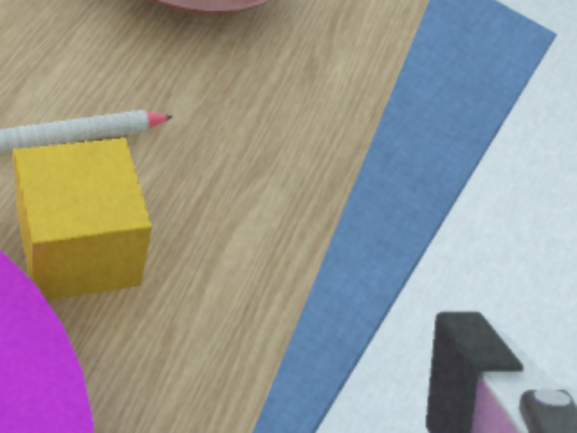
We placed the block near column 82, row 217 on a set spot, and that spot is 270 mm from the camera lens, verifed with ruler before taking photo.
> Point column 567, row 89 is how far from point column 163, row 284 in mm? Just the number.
1477
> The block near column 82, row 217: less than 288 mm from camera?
Yes.
